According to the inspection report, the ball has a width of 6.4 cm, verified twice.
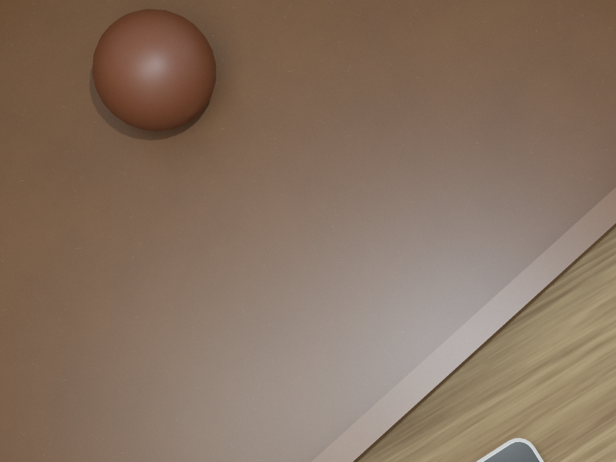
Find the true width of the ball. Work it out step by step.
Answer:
True size ~ 6.4 cm, as given
So the width is 6.4 cm.
